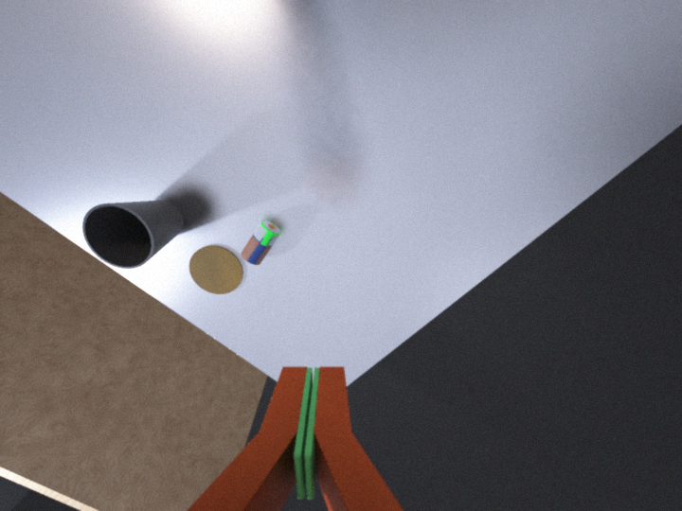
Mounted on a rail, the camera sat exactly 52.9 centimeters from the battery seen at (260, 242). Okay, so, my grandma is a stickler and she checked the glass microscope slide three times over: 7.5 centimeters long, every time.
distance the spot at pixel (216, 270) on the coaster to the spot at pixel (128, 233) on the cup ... 16.7 centimeters
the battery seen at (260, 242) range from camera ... 52.9 centimeters
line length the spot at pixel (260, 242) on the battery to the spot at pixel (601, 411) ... 286.3 centimeters
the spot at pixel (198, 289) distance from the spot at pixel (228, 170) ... 27.3 centimeters
